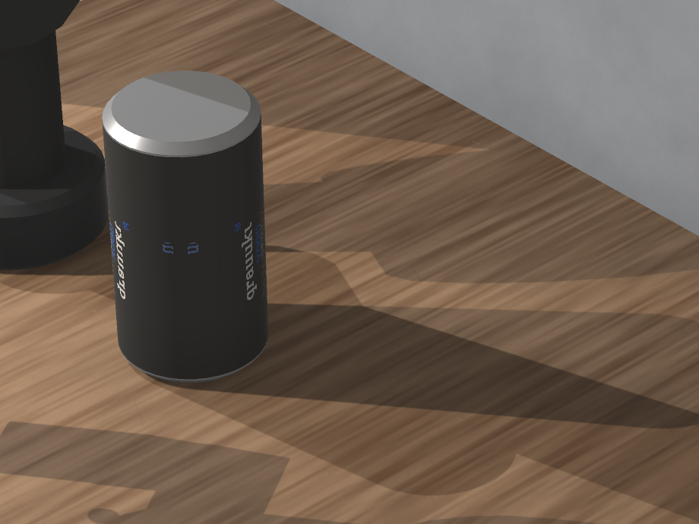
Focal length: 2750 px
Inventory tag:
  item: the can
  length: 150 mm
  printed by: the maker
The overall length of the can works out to 150 mm.
